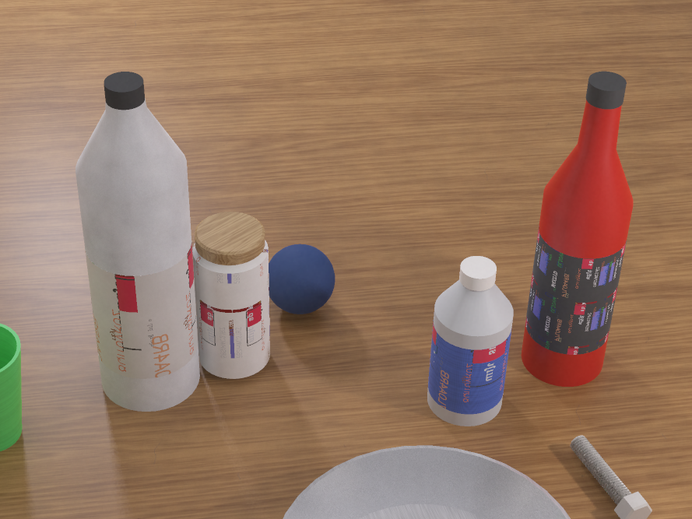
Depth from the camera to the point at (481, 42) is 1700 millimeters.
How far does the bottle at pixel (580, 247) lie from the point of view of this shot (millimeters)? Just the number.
1125
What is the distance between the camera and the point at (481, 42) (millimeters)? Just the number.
1700
